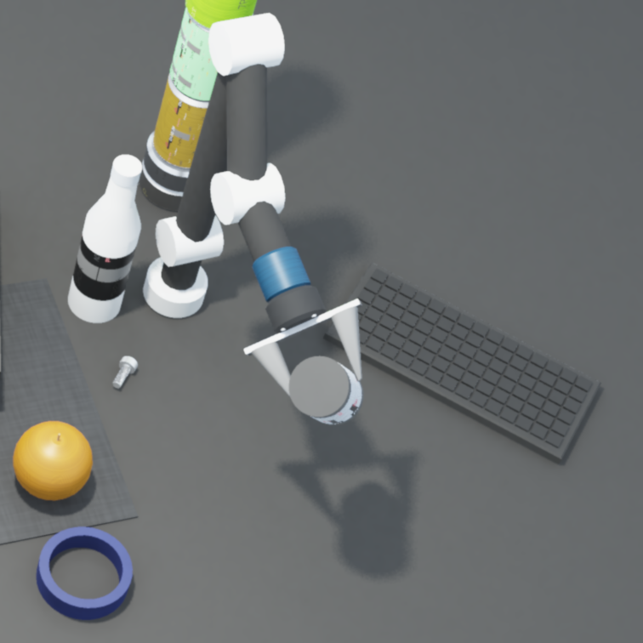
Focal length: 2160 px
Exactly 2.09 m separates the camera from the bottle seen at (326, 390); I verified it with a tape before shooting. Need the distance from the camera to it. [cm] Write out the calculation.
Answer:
Distance ~ 209.0 cm, as given
No estimate is needed, so the answer is 209.0 cm.
